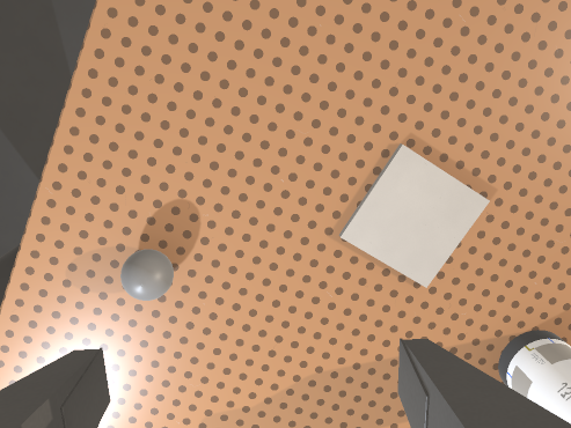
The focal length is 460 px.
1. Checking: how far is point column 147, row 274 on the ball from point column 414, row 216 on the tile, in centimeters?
21.5 centimetres
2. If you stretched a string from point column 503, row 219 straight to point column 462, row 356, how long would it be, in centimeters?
13.2 centimetres
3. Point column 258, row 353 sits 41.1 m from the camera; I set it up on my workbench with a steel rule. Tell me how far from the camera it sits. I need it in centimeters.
Roughly 41.1 centimetres. The 41.1 m figure must have the wrong number or unit.
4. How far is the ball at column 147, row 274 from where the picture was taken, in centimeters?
34.3 centimetres
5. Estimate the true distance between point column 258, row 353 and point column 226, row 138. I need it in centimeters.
19.1 centimetres
